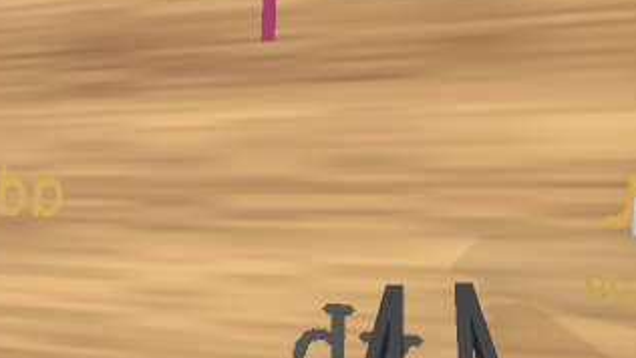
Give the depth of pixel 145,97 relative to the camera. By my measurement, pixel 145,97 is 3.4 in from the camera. 3.4 in.
